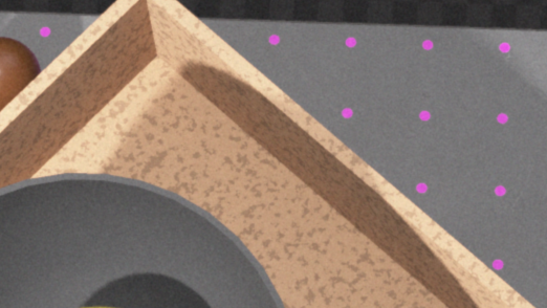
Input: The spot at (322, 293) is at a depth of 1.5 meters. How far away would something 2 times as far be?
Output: 3 meters.
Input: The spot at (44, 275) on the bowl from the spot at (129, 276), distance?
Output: Around 0.04 meters.
